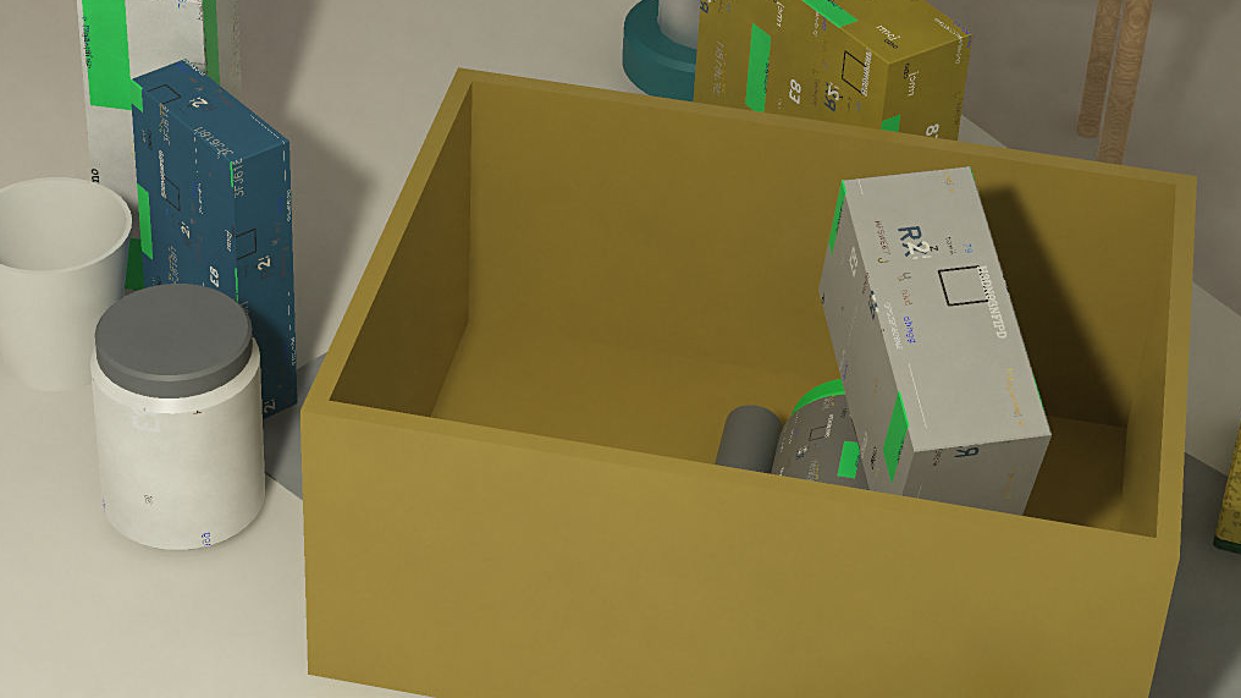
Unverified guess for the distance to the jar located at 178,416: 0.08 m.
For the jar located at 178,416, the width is 0.08 m.
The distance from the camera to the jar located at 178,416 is 1.36 m.
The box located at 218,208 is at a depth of 1.43 m.
